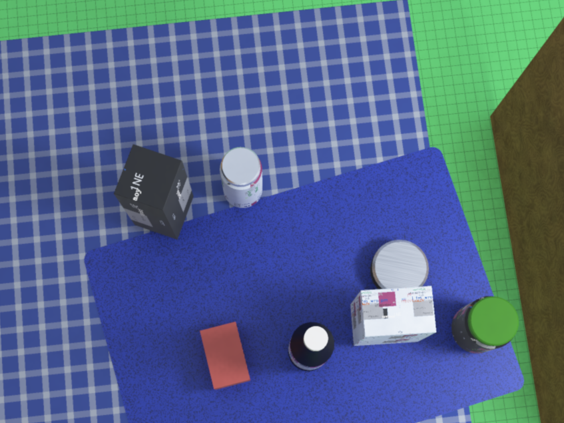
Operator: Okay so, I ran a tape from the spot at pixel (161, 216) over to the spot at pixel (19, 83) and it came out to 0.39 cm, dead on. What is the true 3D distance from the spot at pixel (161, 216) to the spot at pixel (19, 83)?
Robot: That 0.39 cm doesn't fit this picture. I'd estimate 0.39 m.
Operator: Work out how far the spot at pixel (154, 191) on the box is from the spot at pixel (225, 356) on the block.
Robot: around 0.28 m
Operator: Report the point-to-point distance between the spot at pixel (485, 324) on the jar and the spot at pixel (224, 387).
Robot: around 0.39 m
